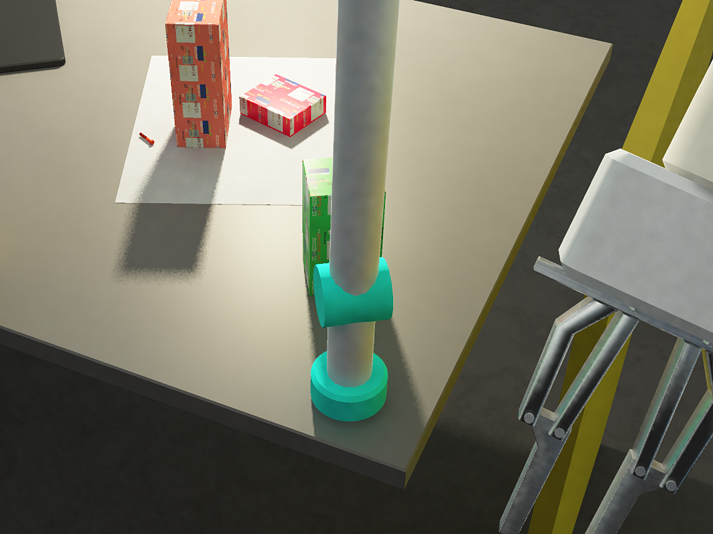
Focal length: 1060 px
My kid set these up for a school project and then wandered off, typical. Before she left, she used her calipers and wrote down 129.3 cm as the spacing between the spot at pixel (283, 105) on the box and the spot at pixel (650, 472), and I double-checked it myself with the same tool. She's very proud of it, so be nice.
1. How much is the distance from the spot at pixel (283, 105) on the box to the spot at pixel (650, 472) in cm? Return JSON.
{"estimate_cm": 129.3}
